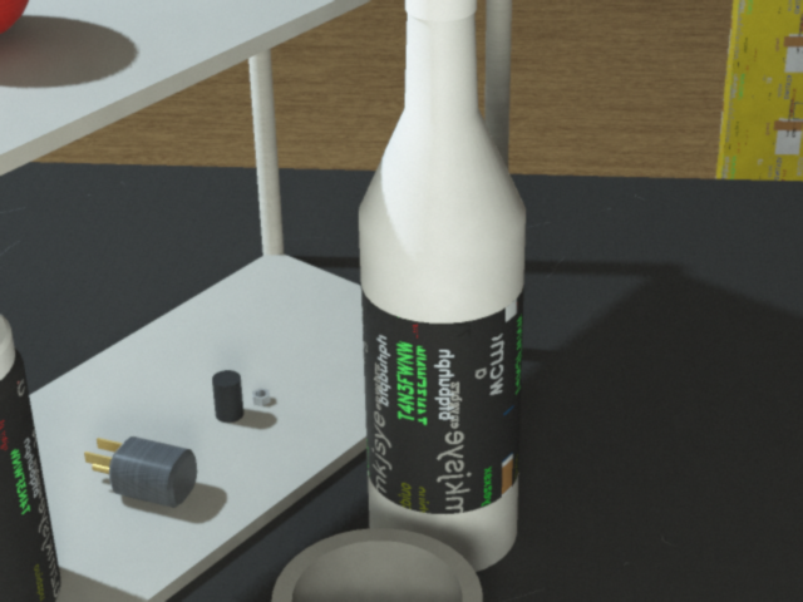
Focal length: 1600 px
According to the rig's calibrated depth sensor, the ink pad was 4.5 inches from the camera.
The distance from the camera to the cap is 34.7 inches.
